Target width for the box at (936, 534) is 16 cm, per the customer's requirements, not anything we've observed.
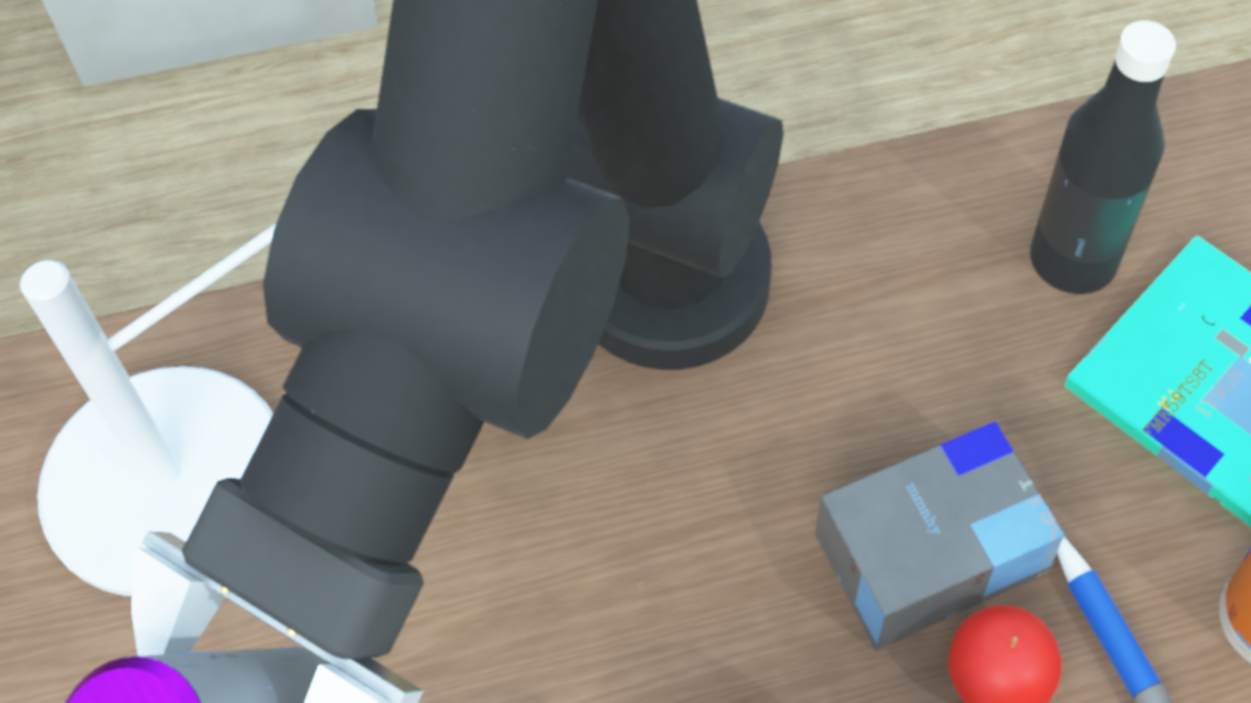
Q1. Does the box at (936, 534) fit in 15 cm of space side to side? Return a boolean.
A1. true

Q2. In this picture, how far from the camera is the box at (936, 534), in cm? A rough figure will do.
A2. It's roughly 99 cm from the lens.

